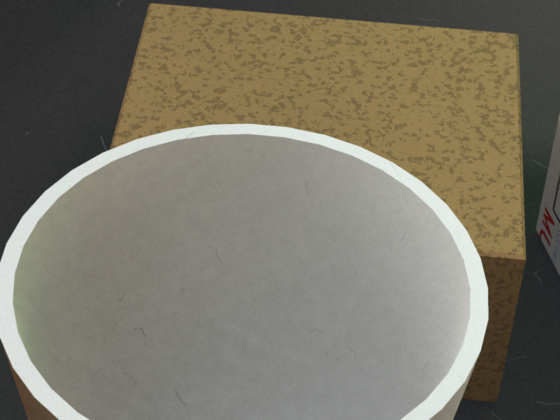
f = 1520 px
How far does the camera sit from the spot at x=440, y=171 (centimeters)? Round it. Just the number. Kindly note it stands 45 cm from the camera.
45
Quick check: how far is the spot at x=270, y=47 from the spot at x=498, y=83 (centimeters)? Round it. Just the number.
7
